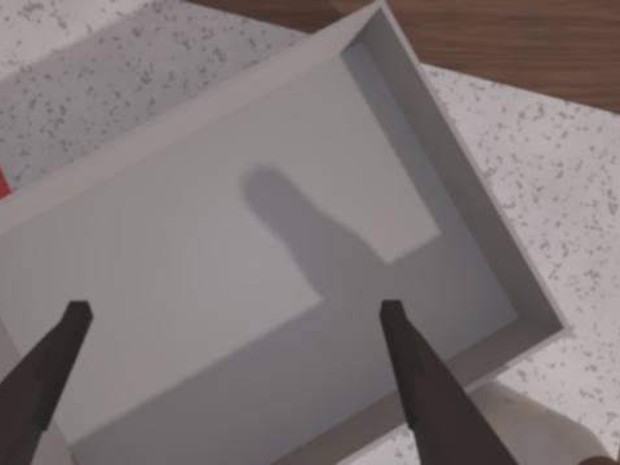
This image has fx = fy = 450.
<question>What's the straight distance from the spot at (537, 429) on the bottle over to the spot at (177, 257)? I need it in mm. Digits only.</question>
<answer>219</answer>
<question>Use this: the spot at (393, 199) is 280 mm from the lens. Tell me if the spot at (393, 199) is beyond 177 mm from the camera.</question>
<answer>Yes</answer>
